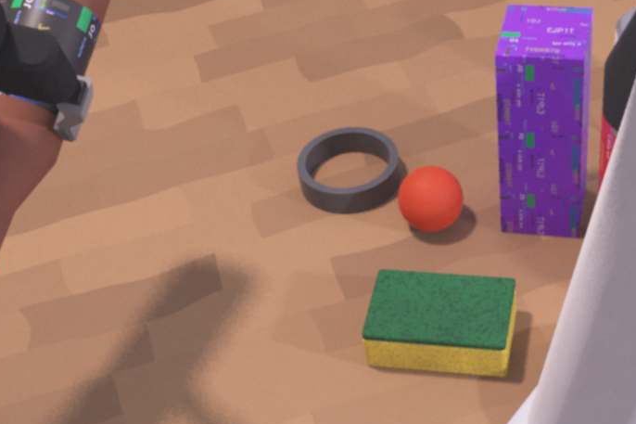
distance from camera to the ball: 37 inches.
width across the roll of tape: 3.5 inches.
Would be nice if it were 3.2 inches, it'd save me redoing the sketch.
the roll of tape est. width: 3.5 inches.
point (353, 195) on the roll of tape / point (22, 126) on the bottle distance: 13.4 inches.
